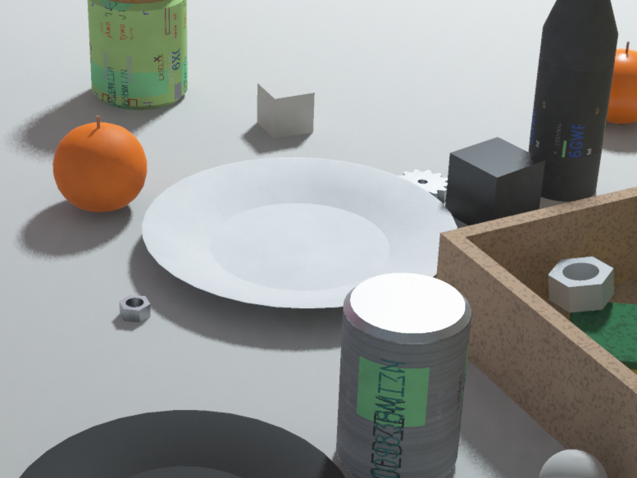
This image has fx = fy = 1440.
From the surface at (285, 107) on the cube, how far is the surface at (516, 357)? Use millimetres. Approximately 424 millimeters.
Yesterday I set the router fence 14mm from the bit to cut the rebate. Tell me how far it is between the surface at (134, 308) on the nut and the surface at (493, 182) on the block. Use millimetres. About 298 millimeters, straight-line.
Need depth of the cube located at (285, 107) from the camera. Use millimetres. Around 1266 millimeters.
